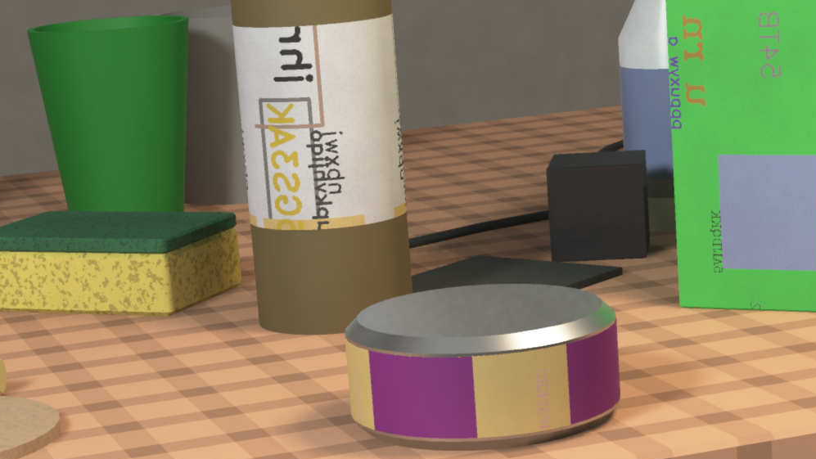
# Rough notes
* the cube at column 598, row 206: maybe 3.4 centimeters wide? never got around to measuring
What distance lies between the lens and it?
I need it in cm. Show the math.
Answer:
Physical span ~ 4.1 cm
Edges: (548, 208), (647, 203)
Span in pixels = sqrt((647 - 548)**2 + (208 - 203)**2) = 99 px
Focal length ~ 2300 px
Depth = focal length * physical span / span in pixels = 2300 * 4.1 / 99 = 95.3 cm
